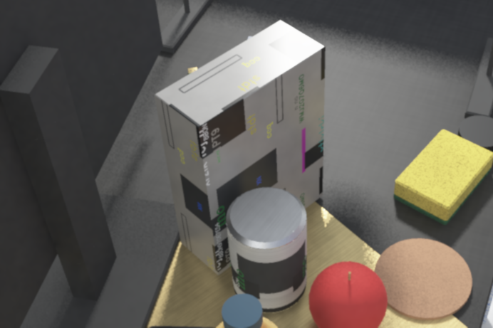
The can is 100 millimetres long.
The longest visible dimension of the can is 100 millimetres.
